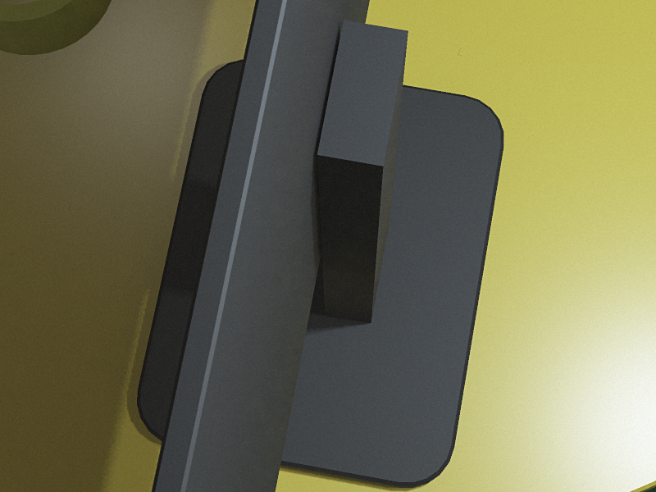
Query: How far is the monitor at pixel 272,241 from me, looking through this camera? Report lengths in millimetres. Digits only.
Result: 497
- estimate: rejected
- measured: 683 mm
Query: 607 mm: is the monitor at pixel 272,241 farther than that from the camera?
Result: yes
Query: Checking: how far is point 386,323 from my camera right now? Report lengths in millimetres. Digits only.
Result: 1179
